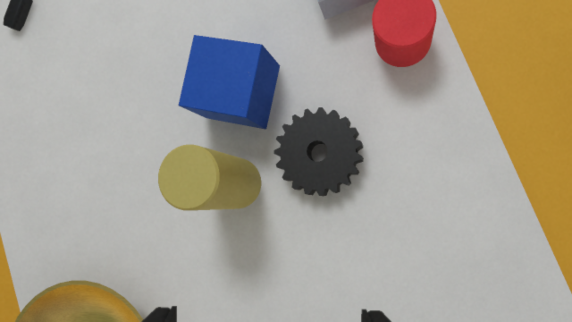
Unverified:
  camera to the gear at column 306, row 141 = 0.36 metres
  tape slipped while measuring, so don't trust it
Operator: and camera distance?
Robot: Relative to the camera, the gear at column 306, row 141 sits at a depth of 0.311 metres.
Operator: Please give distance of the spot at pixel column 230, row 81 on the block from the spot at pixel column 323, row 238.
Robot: Straight-line distance, the spot at pixel column 230, row 81 on the block to the spot at pixel column 323, row 238: 0.122 metres.
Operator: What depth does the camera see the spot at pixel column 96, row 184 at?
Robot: The distance between the lens and the spot at pixel column 96, row 184 is 0.364 metres.
